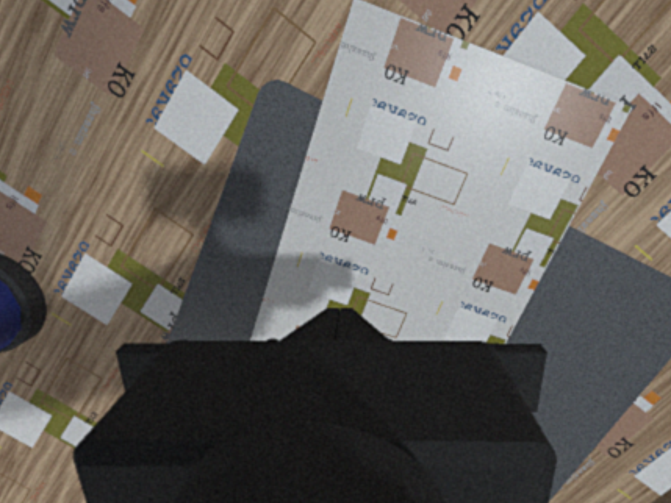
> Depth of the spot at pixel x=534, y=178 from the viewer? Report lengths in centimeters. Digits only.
29.7
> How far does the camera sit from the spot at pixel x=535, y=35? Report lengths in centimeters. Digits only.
27.2
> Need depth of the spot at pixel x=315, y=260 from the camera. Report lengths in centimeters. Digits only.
33.3
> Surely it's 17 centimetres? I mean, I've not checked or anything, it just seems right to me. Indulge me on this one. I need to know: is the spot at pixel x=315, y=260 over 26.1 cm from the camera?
Yes
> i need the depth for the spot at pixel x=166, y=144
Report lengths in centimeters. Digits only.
31.9
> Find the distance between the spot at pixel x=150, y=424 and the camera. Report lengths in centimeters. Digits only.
8.4
